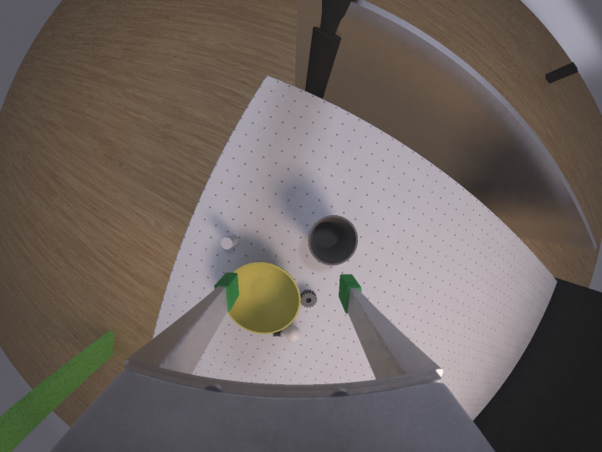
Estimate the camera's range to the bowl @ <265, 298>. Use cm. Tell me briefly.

41.6 centimetres or so.

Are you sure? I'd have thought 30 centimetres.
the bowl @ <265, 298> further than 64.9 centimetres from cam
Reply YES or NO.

NO

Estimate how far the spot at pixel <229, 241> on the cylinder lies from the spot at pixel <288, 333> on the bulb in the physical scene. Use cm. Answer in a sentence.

I get 19.7 centimetres.

